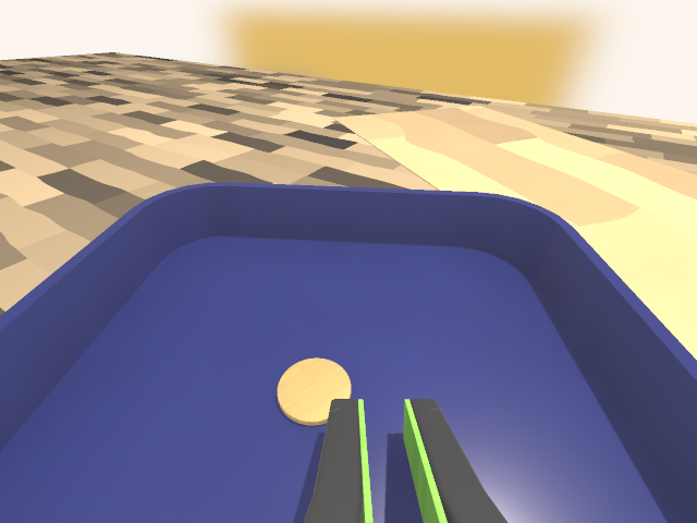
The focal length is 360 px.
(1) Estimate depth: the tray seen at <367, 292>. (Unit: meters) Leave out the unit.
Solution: 0.151
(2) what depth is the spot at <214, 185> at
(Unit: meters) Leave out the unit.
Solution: 0.172
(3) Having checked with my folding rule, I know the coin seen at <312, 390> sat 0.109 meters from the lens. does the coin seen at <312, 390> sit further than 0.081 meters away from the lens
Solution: yes
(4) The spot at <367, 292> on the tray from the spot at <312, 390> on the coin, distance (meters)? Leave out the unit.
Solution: 0.053
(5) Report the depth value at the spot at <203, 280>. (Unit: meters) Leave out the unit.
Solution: 0.155
